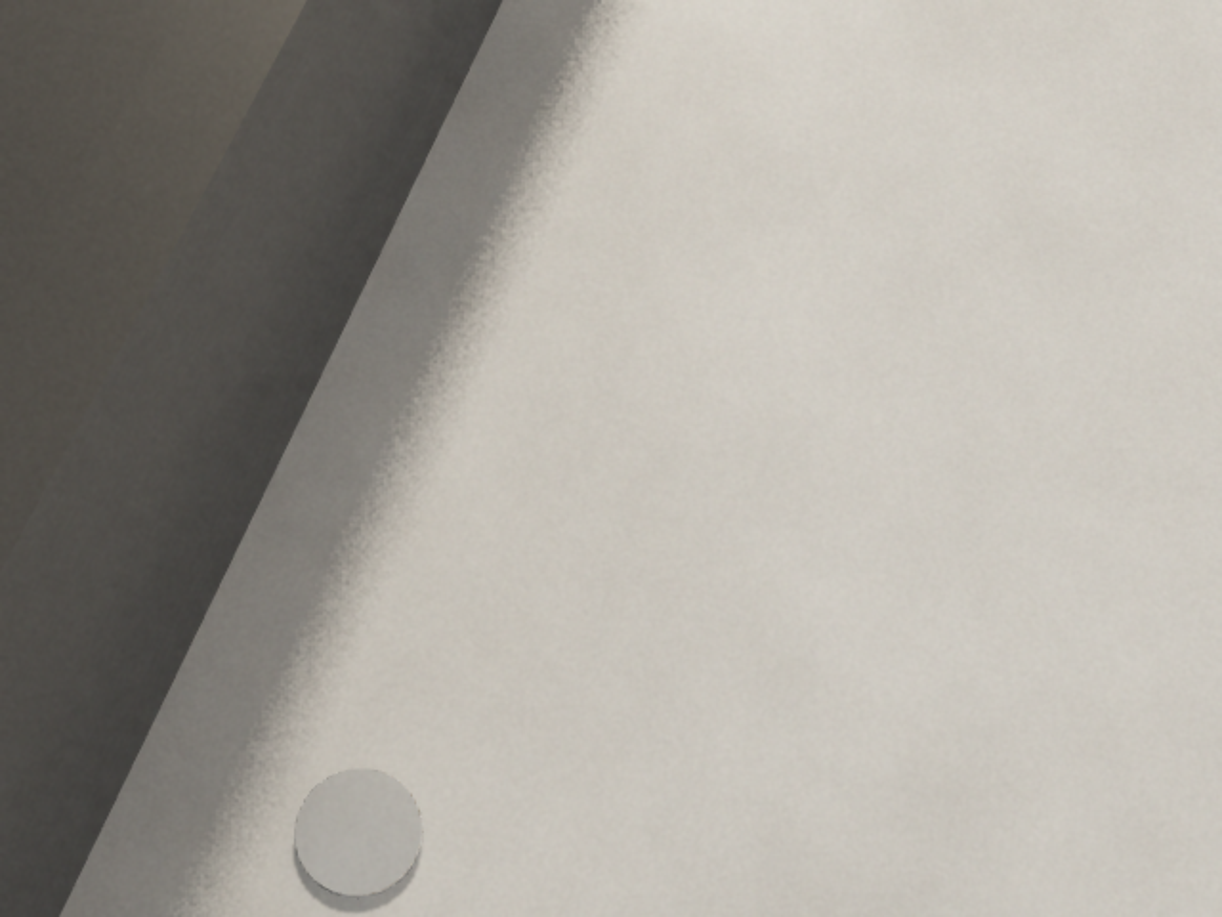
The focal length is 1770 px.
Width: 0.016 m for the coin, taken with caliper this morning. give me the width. 0.016 m.
